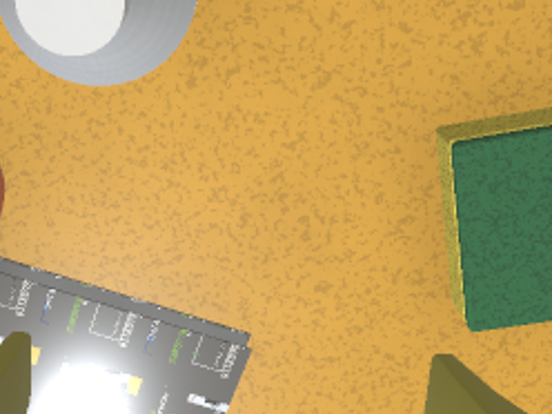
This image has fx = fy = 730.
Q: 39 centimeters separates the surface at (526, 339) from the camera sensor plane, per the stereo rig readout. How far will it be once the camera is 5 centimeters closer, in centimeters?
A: 34 centimeters
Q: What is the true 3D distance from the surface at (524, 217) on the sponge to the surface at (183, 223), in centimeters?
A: ~15.2 centimeters
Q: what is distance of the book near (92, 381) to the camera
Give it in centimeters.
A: ~36.6 centimeters
